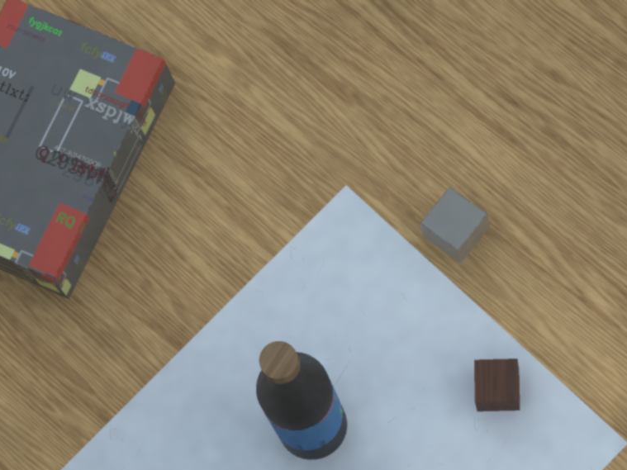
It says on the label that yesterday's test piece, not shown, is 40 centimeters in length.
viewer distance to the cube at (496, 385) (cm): 219
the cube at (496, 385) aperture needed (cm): 4
